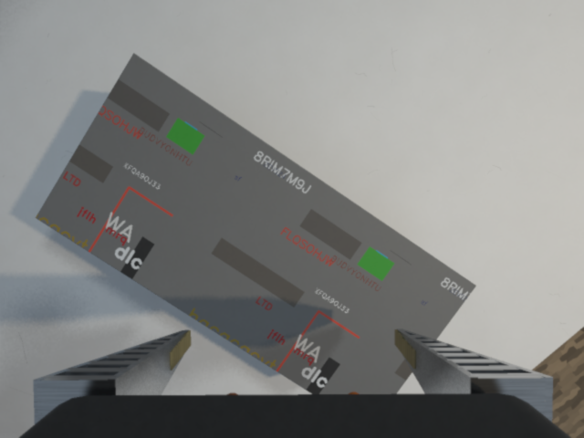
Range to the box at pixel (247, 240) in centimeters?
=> 16.1 centimeters.
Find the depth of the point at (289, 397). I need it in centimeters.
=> 6.9 centimeters.
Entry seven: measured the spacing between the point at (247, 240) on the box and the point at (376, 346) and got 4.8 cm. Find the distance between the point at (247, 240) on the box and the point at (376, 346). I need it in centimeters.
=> 4.8 centimeters.
